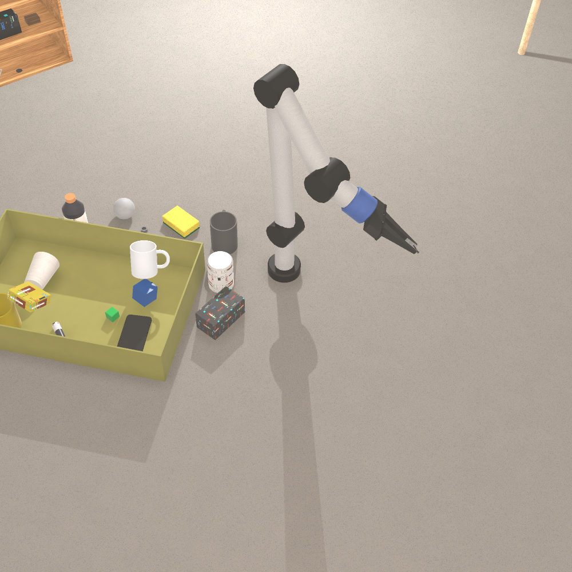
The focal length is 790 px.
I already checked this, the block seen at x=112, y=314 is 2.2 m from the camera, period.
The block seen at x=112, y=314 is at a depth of 2.2 m.
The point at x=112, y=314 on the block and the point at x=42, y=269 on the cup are 0.25 m apart.
